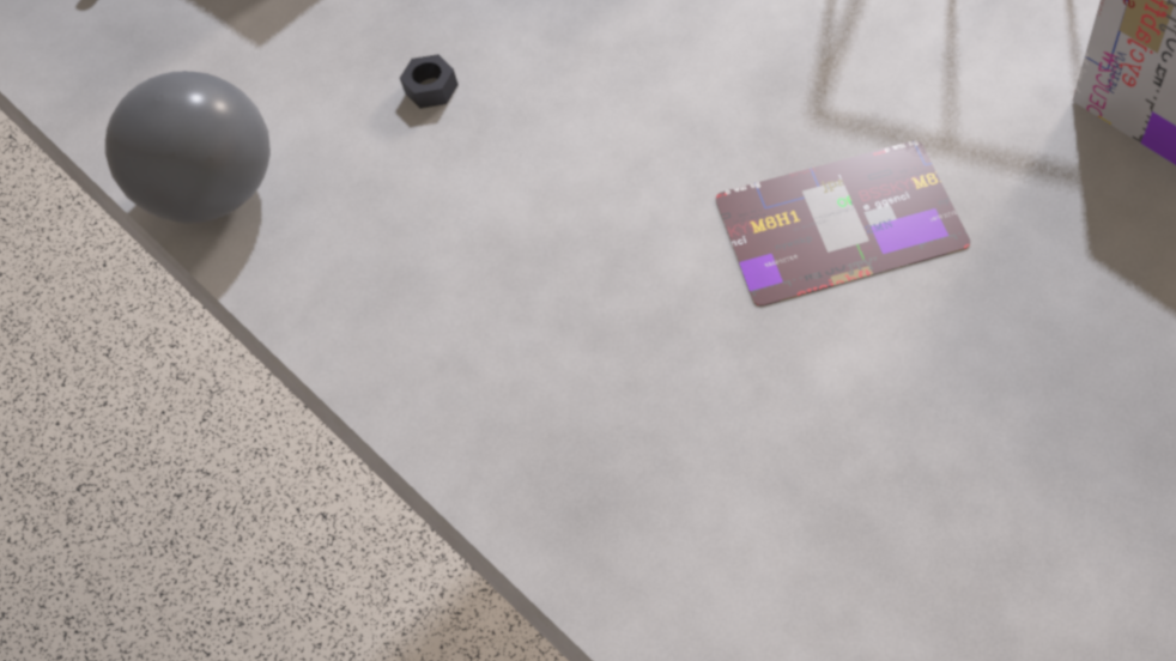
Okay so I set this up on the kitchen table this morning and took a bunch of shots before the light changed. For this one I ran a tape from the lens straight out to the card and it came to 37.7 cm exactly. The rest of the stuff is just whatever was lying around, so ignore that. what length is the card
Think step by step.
Depth = 37.7 cm, as given
Edge pixels: (734, 251), (945, 191)
Span in the image = sqrt((945 - 734)^2 + (251 - 191)^2) = 219 px
Focal length: about 1310 px
Real span = depth * span in the image / focal length = 37.7 * 219 / 1310 = 6.3 cm
